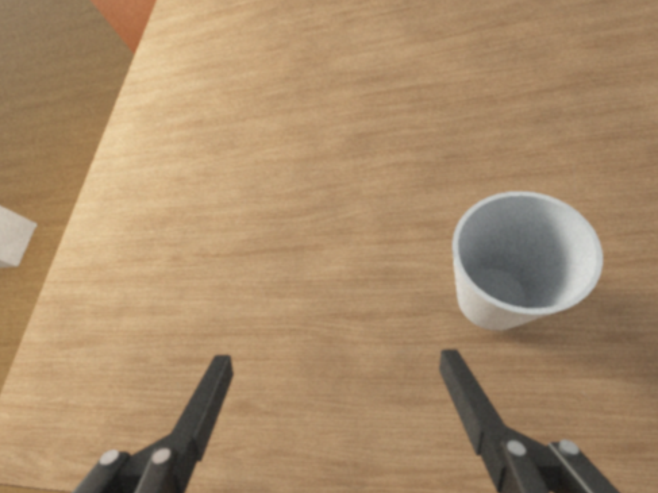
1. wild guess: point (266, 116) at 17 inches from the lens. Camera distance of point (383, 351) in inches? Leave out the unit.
11.8
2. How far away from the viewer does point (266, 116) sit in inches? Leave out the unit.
18.2
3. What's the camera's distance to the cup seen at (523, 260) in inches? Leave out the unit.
10.7
